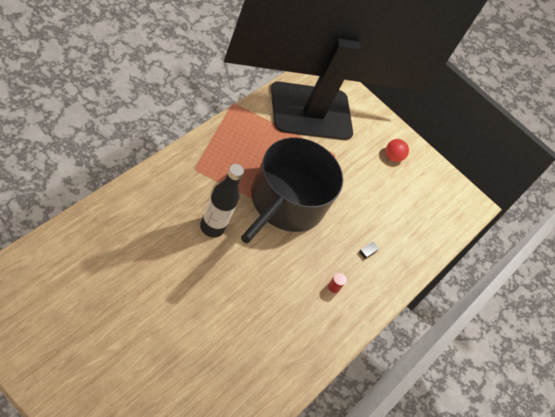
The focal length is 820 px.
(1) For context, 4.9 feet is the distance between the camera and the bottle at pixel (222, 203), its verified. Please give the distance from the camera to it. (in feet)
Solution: 4.9
